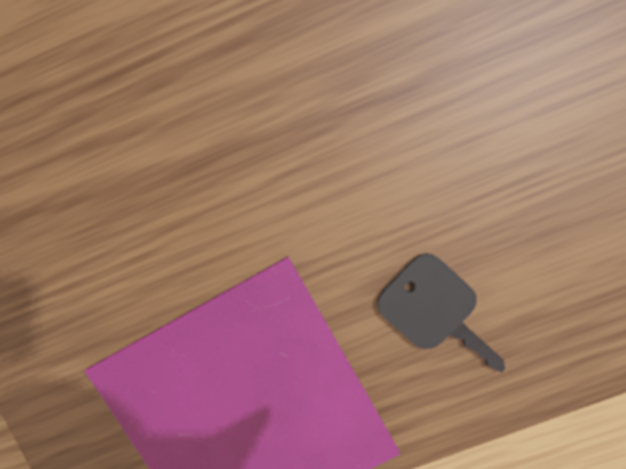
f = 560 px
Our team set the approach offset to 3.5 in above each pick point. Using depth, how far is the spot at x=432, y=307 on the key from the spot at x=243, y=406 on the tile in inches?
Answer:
Approx. 3 in.
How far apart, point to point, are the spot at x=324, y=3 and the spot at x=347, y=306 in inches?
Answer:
Approx. 4 in.
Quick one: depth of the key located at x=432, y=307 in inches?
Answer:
Approx. 7.8 in.
